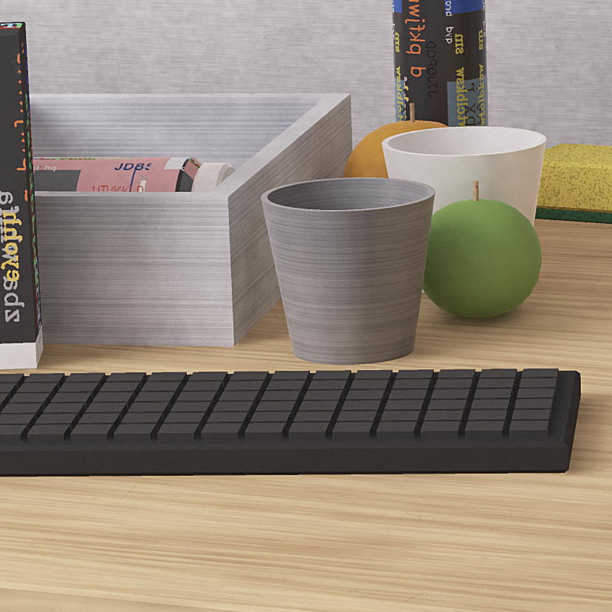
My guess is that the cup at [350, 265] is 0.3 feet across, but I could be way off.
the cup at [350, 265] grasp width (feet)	0.2
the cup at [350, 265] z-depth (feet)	5.9
